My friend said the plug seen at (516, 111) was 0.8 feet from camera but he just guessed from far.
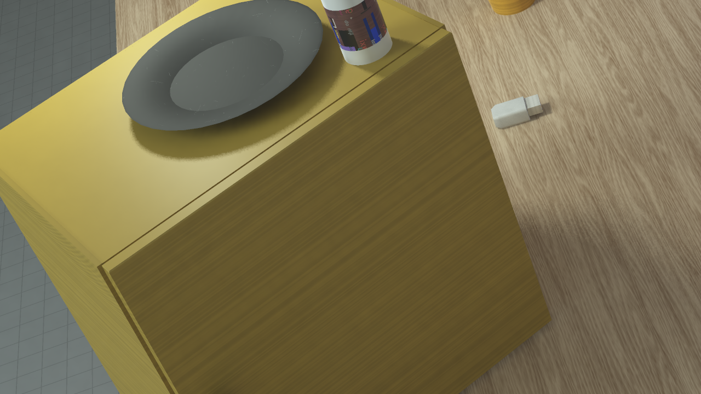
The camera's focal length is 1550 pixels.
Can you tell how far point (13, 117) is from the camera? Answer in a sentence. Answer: The range from the camera to point (13, 117) is 11.6 feet.
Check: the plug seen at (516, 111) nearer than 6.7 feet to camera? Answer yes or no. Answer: yes
